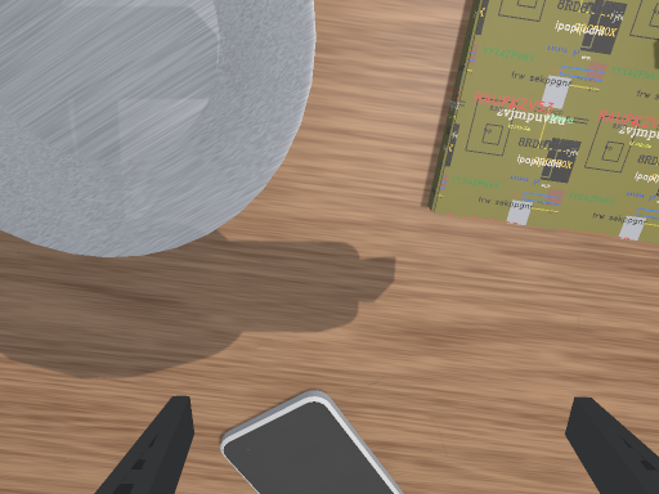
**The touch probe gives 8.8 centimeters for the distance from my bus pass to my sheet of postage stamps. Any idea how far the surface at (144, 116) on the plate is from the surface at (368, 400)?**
The vector from the surface at (144, 116) on the plate to the surface at (368, 400) has a length of 17.8 centimeters.

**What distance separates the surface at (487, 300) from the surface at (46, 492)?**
In the real scene, the surface at (487, 300) and the surface at (46, 492) are separated by 27.9 centimeters, point to point.

